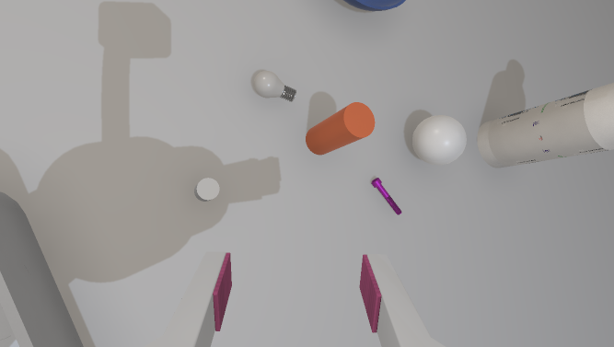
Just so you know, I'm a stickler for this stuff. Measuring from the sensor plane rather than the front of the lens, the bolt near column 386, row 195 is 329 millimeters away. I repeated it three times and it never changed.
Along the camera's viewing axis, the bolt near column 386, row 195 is 329 millimeters out.
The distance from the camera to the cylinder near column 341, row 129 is 253 millimeters.
